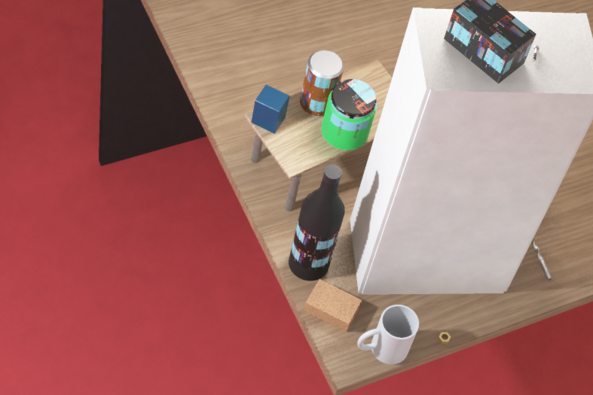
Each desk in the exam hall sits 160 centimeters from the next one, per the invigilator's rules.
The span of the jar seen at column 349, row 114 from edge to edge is 9 centimeters.
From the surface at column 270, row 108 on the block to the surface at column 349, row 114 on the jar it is 15 centimeters.
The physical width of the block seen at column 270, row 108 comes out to 6 centimeters.
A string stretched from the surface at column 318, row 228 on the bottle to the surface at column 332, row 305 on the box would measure 17 centimeters.
